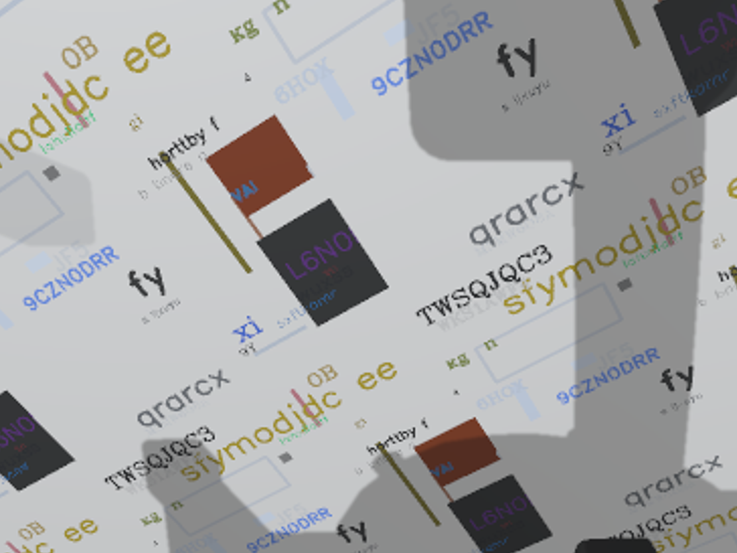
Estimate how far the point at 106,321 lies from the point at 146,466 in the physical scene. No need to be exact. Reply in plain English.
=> Estimated: 3 cm.
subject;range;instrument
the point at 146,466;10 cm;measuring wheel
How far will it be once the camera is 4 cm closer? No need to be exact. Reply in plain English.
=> That would be 6 cm.
